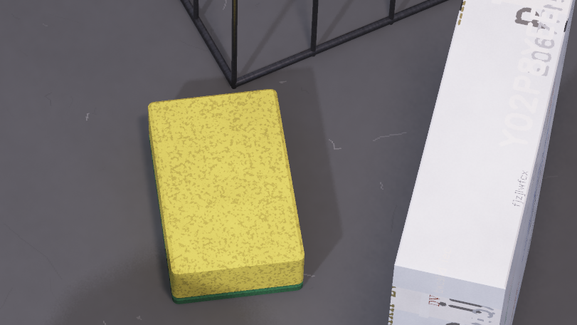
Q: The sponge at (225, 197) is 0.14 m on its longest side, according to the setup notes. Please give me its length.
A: 0.14 m
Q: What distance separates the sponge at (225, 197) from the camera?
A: Approximately 1.93 m
